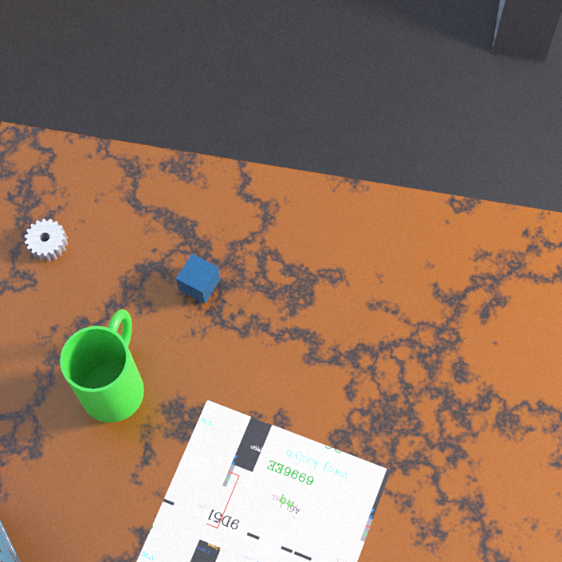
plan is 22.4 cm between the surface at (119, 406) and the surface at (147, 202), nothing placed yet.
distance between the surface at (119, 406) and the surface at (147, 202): 26.3 cm
